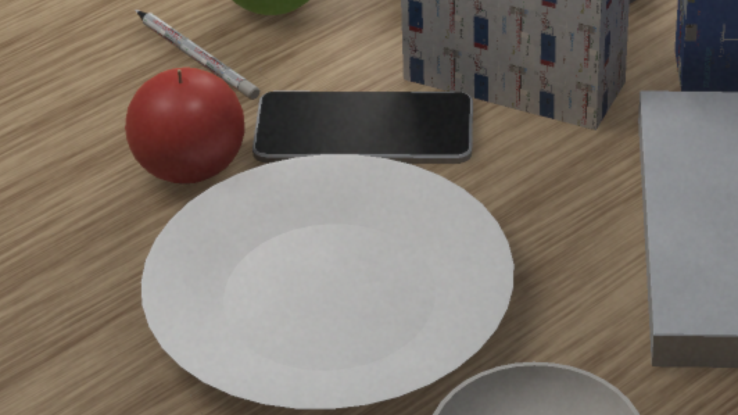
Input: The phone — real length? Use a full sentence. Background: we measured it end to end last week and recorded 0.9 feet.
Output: The span of the phone along its longest direction is 0.9 feet.
